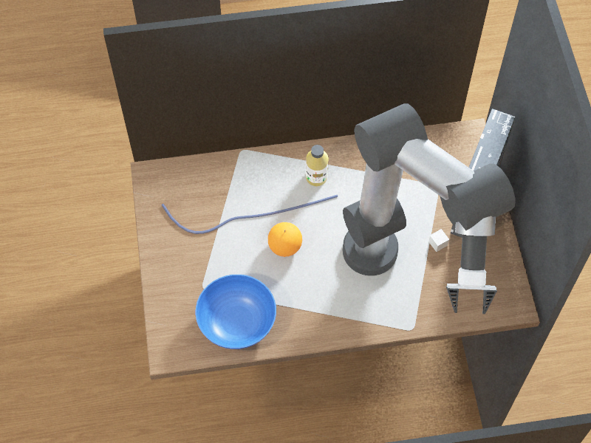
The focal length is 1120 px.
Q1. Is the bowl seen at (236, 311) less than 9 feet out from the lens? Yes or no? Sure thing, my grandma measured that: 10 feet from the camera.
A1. no

